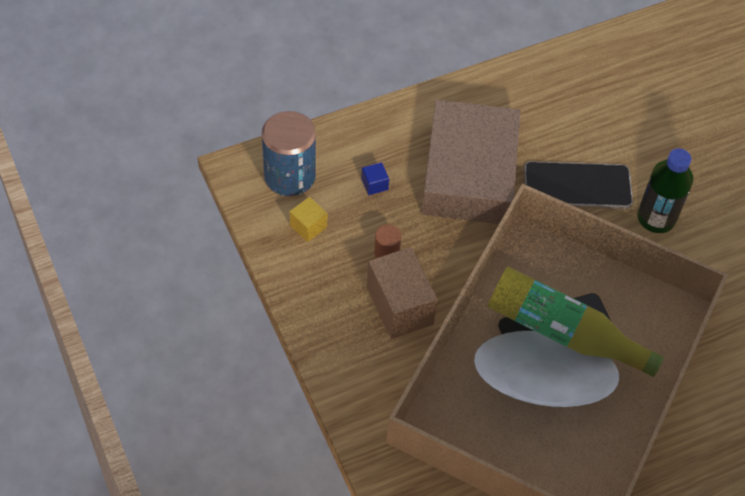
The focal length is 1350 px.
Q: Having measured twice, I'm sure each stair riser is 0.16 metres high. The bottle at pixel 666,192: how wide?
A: 0.05 metres
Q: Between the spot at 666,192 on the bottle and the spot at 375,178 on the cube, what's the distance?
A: 0.4 metres
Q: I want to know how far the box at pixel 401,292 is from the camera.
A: 1.76 metres
